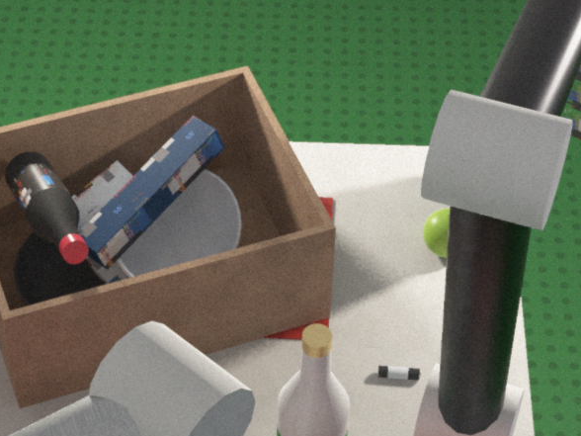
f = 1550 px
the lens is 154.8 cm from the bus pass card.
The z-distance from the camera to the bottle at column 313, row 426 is 160.4 cm.
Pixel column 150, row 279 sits 176.3 cm from the camera.
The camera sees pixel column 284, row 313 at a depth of 190.5 cm.
